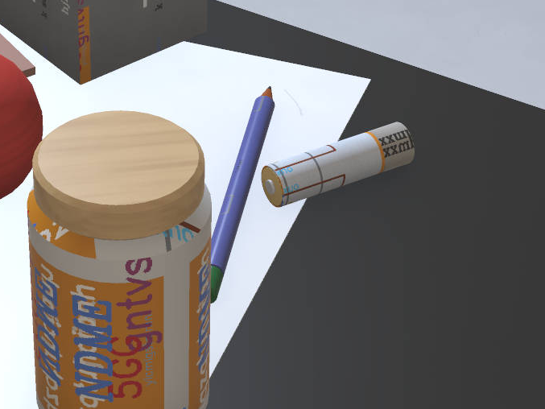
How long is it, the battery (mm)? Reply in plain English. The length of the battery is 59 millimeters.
59mm, going by the figure you gave.

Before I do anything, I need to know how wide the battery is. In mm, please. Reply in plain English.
16mm wide.

